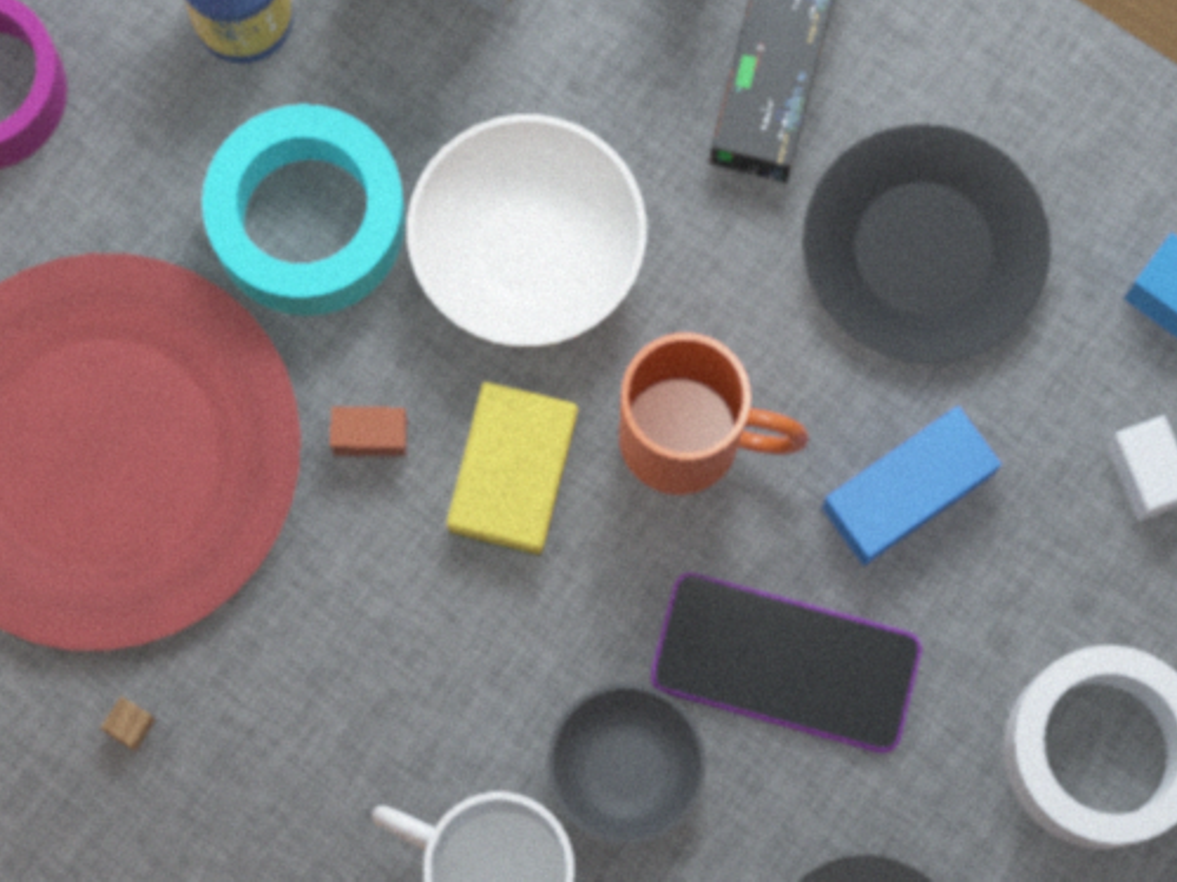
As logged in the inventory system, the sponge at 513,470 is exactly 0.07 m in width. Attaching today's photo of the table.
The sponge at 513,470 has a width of 0.07 m.
